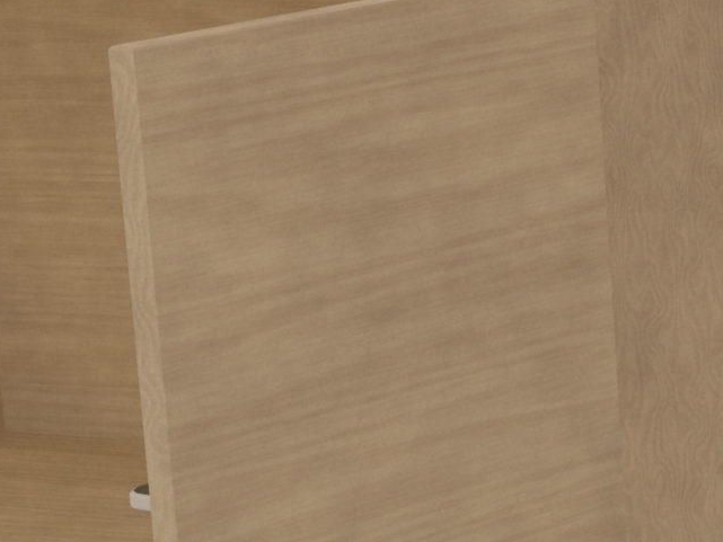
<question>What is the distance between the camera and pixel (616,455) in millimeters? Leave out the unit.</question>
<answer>1241</answer>
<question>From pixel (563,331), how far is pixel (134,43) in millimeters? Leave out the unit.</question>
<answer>221</answer>
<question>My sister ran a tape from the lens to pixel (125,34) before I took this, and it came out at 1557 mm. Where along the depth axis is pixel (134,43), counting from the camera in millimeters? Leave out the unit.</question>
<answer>1087</answer>
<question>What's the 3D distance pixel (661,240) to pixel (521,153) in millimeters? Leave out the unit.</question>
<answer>122</answer>
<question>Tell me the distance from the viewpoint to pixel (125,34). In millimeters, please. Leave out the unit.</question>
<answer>1557</answer>
